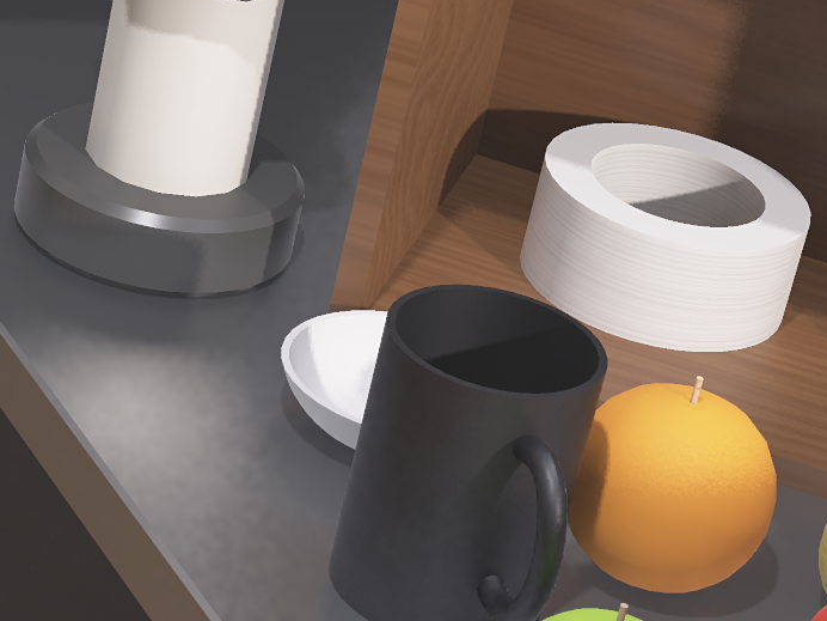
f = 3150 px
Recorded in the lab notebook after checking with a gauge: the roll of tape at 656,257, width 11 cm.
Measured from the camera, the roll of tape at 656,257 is 125.3 cm away.
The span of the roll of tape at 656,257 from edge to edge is 11 cm.
